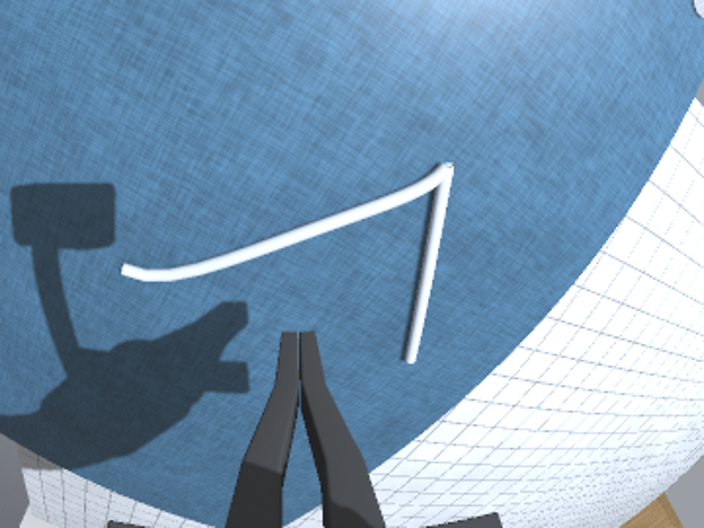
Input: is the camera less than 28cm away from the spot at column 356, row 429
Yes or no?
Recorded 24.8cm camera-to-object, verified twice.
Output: Yes
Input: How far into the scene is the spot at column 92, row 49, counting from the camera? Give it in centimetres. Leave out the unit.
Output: 12.1
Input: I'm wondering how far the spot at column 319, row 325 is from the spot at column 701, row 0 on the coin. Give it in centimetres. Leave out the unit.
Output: 26.3
